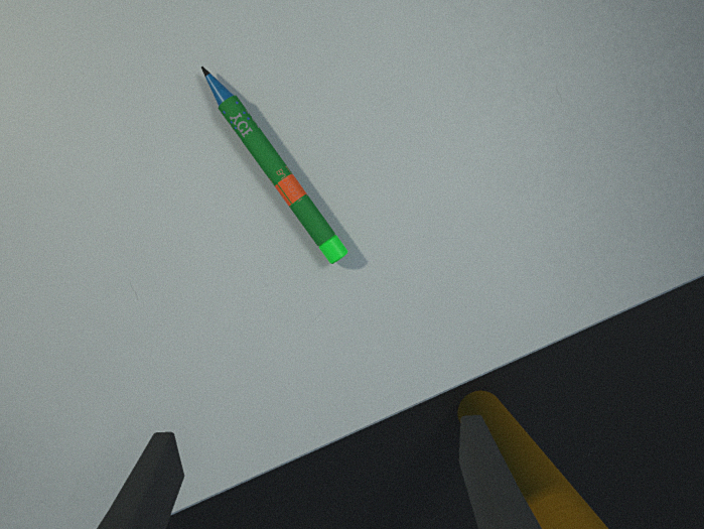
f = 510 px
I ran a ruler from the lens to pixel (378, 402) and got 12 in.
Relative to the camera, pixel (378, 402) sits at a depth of 12 in.
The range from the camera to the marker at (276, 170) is 10.9 in.
